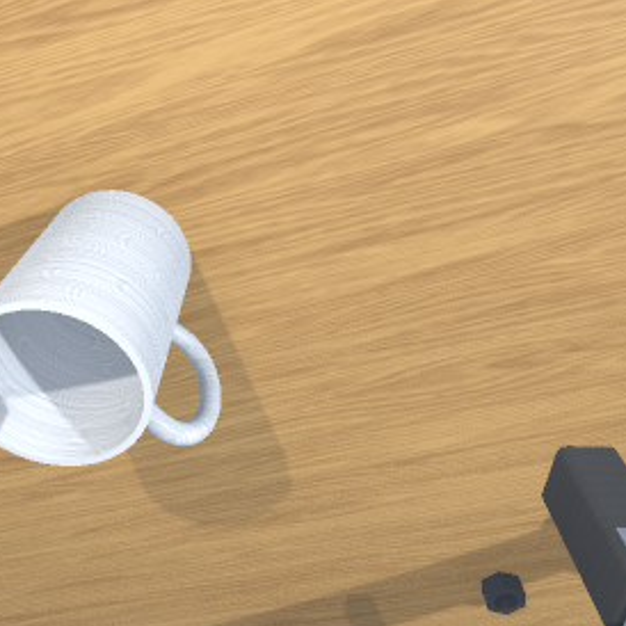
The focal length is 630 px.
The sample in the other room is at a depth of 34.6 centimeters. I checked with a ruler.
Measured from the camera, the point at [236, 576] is 44.1 centimeters away.
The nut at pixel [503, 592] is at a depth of 43.6 centimeters.
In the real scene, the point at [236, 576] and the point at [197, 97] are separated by 32.9 centimeters, point to point.
